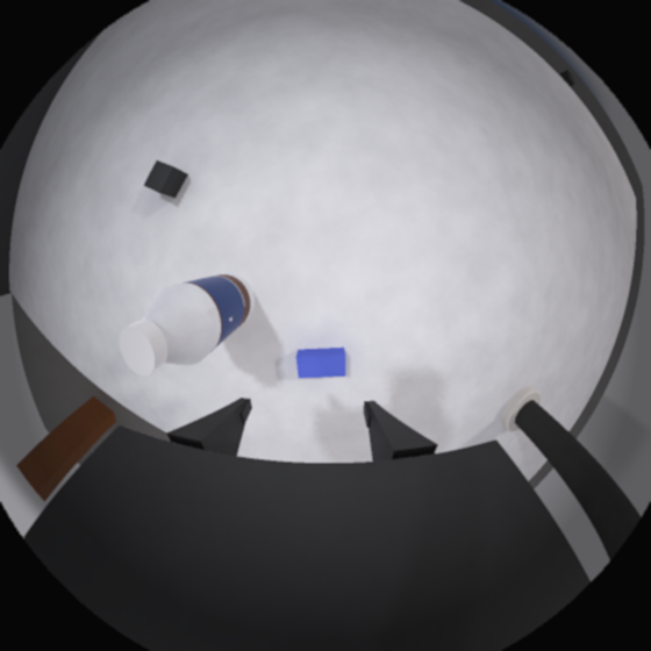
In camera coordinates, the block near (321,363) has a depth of 23.8 centimetres.
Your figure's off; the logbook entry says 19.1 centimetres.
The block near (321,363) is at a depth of 19.1 centimetres.
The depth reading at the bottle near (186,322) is 9.9 centimetres.
